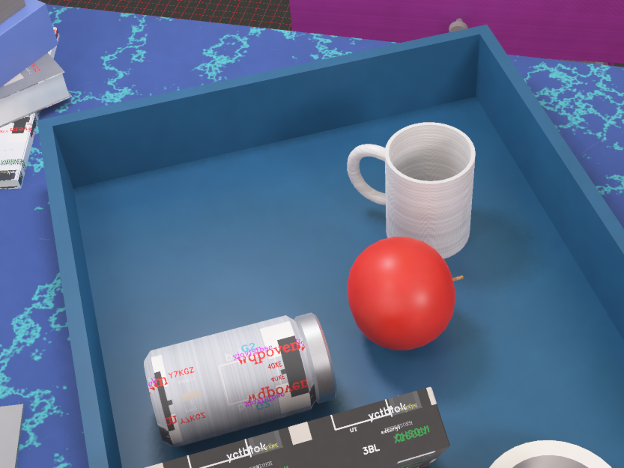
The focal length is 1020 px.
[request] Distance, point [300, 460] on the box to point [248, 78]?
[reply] approximately 38.4 cm
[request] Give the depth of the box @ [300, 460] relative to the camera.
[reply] approximately 61.2 cm
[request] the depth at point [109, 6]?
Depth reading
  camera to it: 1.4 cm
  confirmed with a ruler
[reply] About 230.4 cm, going by the photo. Is 1.4 cm a typo?
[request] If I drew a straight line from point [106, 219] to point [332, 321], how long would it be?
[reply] approximately 22.5 cm
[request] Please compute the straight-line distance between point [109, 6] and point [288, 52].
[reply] approximately 138.4 cm
